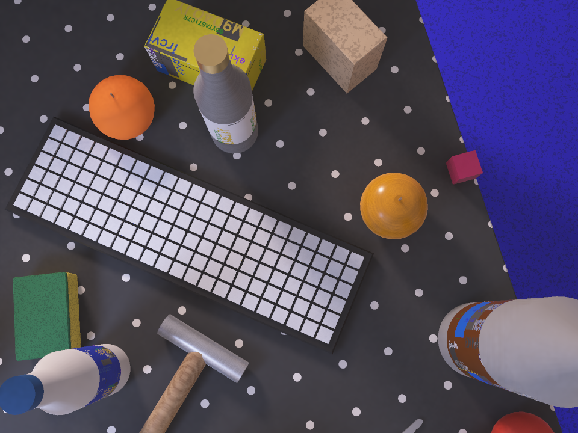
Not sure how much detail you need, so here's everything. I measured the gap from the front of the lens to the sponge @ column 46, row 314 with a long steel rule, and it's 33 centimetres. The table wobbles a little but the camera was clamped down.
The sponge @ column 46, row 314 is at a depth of 33 centimetres.
